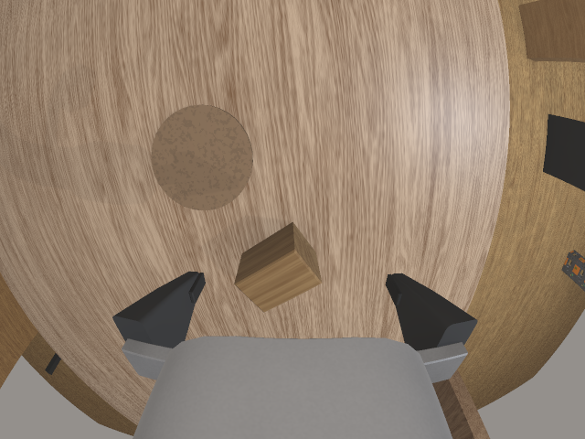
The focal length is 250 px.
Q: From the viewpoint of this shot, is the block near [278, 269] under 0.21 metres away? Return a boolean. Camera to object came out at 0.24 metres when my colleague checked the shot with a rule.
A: False
